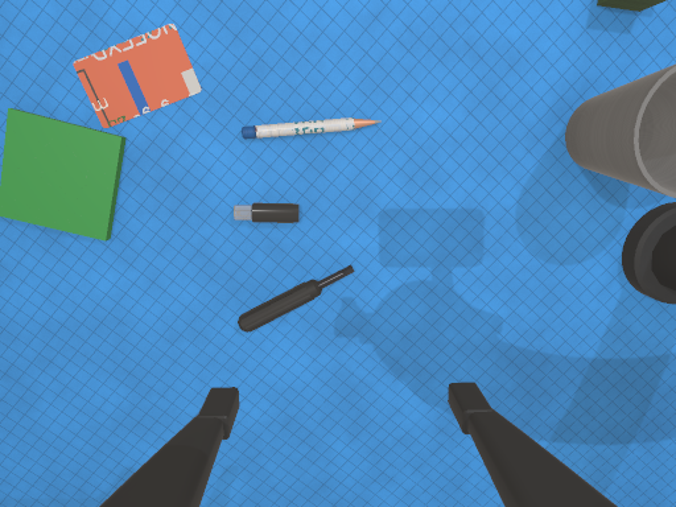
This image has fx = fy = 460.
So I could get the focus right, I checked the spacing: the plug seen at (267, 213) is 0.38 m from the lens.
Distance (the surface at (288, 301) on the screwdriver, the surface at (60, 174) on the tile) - 0.211 m
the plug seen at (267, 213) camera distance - 0.38 m
